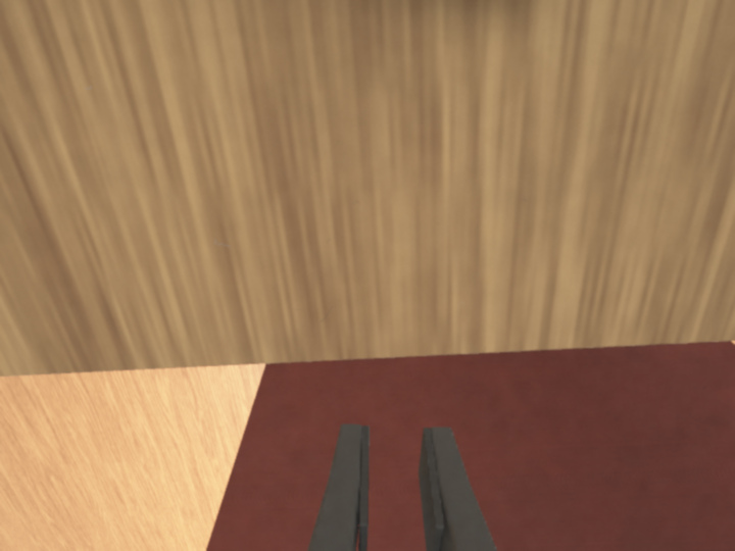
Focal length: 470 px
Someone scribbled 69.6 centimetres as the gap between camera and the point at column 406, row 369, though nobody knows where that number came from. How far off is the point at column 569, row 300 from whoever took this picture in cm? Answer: Approximately 18.6 centimetres.
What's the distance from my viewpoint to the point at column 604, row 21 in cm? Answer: Roughly 14.1 centimetres from the viewpoint.
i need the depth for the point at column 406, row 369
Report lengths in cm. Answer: The camera is 65.2 centimetres from the point at column 406, row 369.
